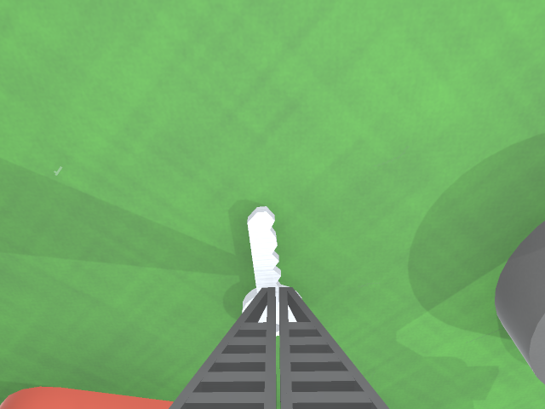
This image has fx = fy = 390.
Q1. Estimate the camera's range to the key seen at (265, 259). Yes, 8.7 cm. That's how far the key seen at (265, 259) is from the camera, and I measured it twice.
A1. 8.7 cm

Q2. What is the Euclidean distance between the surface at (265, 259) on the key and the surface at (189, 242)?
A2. 1.7 cm

